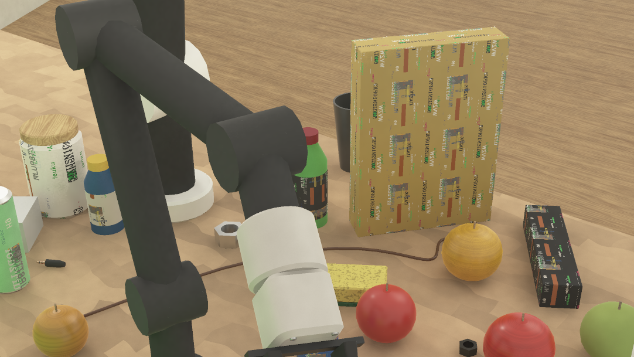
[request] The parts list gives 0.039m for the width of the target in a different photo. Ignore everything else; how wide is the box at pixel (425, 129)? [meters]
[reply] 0.202m
